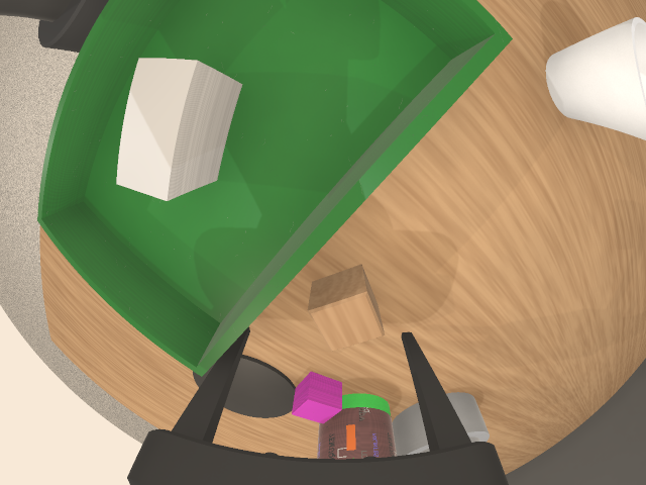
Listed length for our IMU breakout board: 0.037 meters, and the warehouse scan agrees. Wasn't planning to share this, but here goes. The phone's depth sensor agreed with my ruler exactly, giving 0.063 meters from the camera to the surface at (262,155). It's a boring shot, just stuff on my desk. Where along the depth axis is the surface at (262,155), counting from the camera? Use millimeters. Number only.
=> 63
